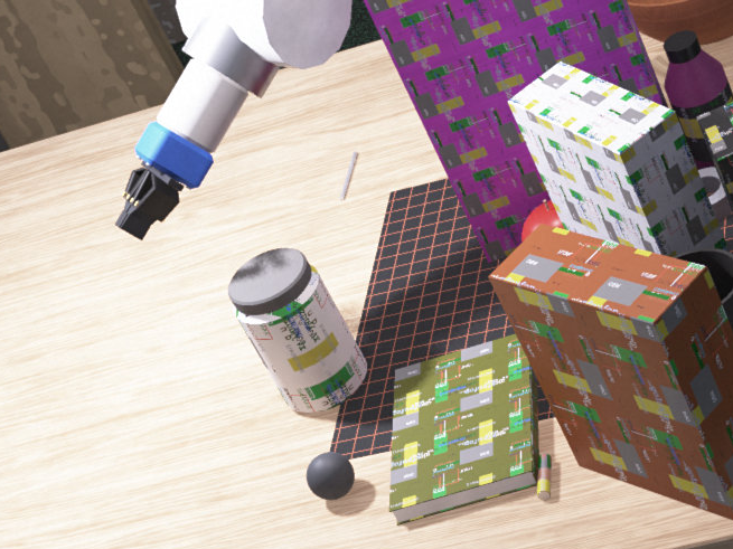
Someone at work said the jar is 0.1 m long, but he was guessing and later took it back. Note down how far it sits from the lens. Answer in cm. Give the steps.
Physical span ≈ 14.5 cm
Endpoints: (255, 256), (339, 403)
Span in the image = √((339 - 255)² + (403 - 256)²) = 169 px
Focal length ≈ 2320 px
Distance = focal length × physical span / span in the image = 2320 × 14.5 / 169 = 199.1 cm
